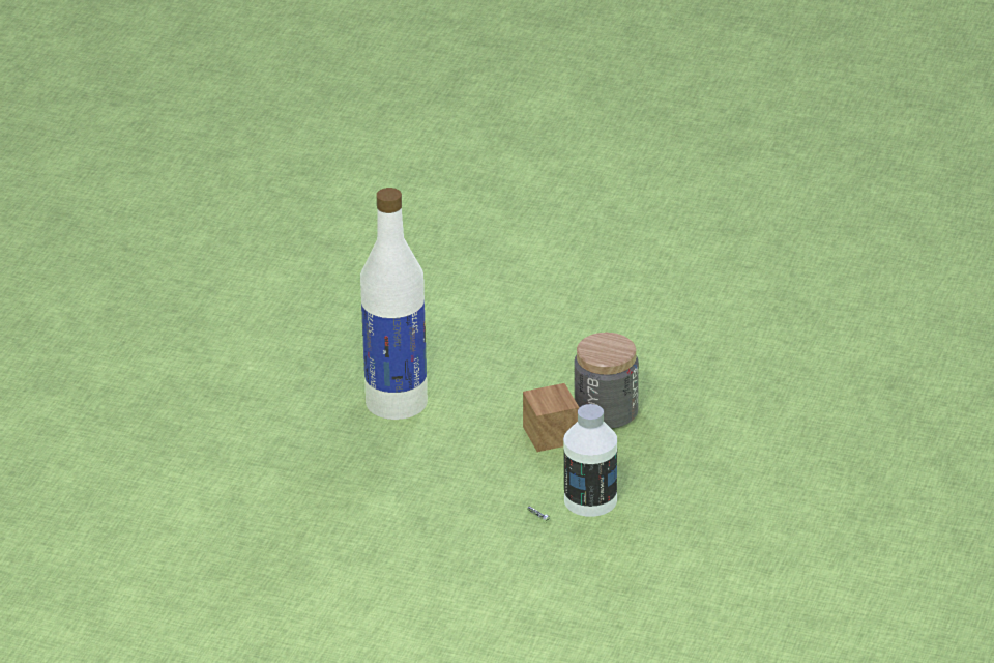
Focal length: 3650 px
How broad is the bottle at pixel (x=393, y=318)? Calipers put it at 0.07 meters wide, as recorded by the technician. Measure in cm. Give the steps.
Actual size = 7.0 cm (from the question)
There's nothing to calculate: the width is 7.0 cm.
